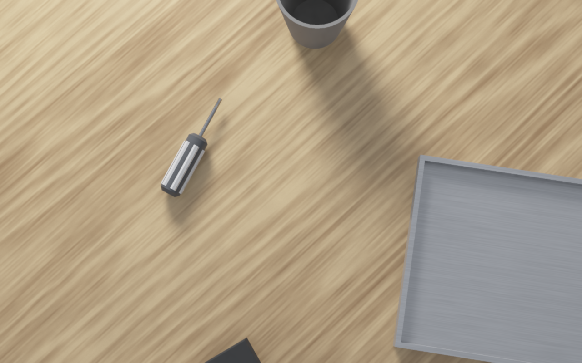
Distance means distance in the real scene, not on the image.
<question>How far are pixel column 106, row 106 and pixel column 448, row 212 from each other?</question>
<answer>approx. 336 millimetres</answer>
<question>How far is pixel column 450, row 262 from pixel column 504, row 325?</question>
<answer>approx. 73 millimetres</answer>
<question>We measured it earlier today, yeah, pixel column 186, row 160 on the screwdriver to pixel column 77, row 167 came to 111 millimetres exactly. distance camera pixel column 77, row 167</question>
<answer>approx. 685 millimetres</answer>
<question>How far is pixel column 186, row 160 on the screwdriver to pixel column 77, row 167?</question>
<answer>111 millimetres</answer>
